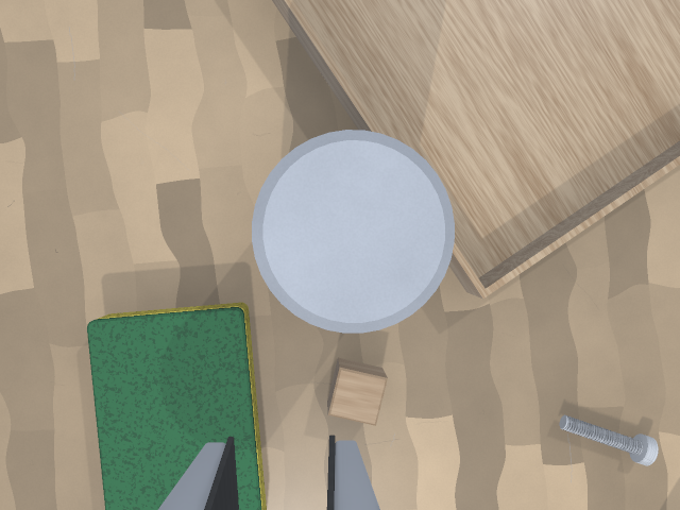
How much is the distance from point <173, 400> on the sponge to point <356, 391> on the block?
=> 88 mm
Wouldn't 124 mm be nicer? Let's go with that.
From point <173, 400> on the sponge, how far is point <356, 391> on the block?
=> 88 mm
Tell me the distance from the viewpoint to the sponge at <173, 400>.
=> 281 mm
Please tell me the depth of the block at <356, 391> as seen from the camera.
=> 285 mm
